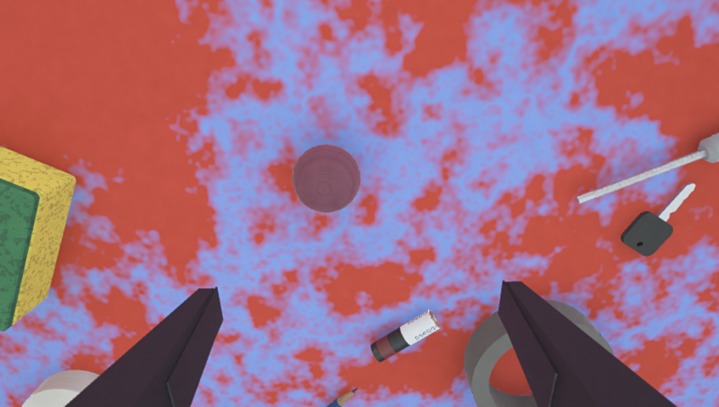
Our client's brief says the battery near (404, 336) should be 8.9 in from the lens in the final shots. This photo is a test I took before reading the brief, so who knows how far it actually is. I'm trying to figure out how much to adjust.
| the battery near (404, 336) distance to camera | 11.5 in |
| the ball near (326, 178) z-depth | 8.9 in |
